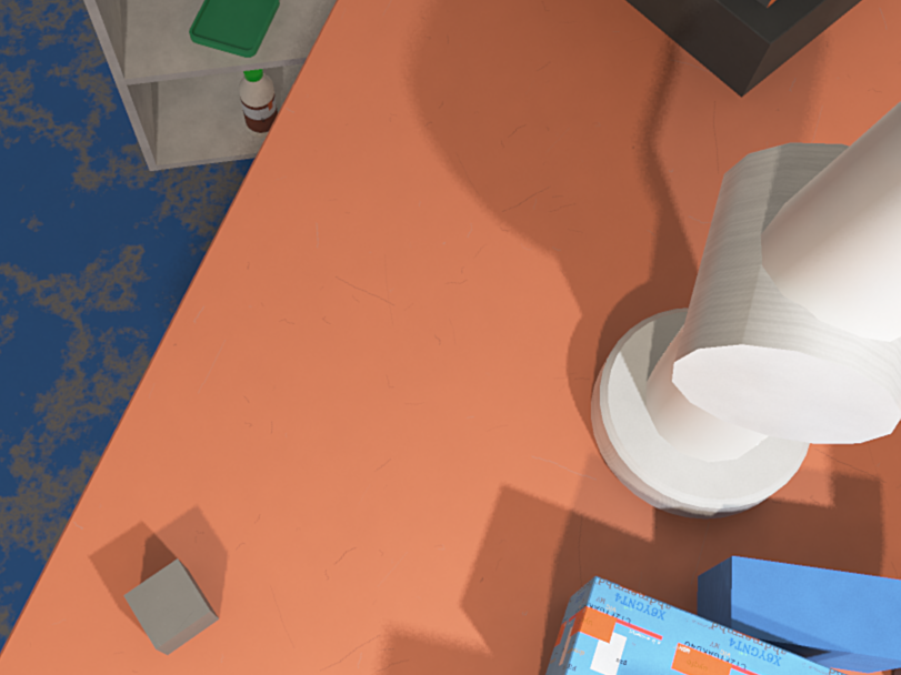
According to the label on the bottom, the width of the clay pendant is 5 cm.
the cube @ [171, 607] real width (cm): 4
